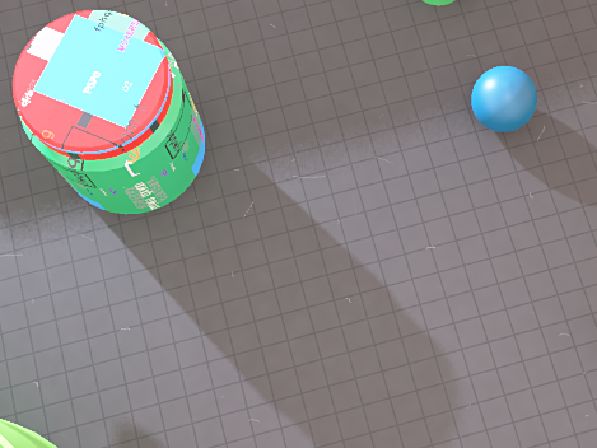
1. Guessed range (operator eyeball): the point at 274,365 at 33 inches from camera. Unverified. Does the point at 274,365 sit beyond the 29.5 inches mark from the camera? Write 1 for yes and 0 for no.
0
